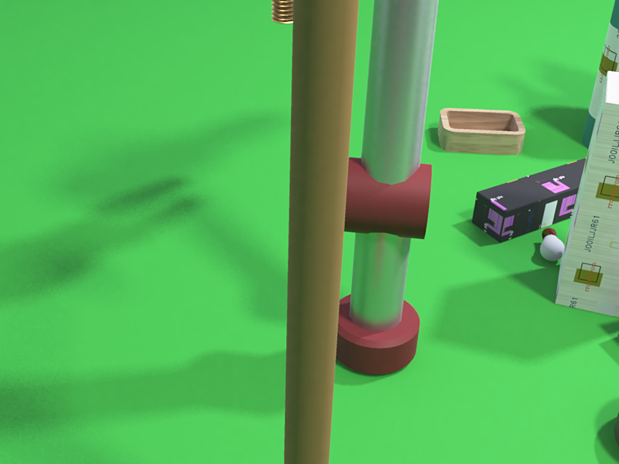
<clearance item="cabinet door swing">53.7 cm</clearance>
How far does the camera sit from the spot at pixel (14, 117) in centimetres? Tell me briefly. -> Approximately 101.4 cm.
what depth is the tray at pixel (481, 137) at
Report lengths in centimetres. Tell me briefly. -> 95.9 cm, roughly.
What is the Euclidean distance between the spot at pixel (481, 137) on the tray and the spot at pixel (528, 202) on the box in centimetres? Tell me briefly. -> roughly 17.5 cm
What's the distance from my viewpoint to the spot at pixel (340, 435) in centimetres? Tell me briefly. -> Looks like 59.3 cm.
